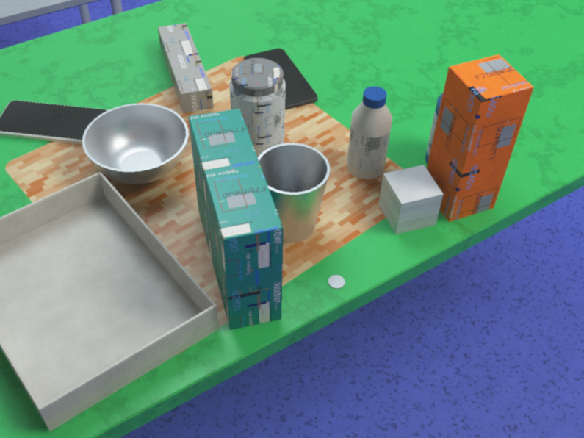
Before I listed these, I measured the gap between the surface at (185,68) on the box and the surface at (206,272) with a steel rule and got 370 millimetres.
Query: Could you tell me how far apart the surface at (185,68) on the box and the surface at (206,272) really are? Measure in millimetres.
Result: 370 millimetres.
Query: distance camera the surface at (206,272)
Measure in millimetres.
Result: 859 millimetres.
